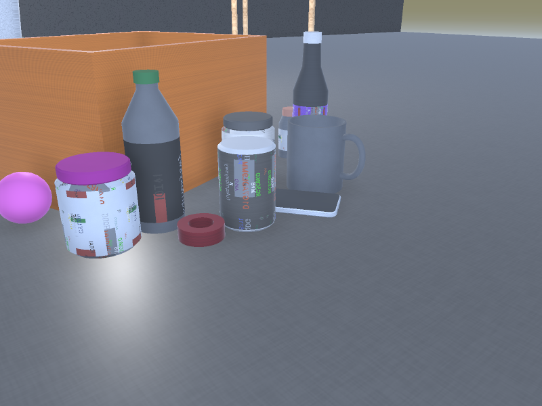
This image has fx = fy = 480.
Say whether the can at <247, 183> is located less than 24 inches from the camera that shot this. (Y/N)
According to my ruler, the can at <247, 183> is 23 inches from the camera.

Y

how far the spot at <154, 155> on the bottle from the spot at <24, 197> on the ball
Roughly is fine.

7 inches

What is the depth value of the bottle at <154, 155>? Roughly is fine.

22 inches

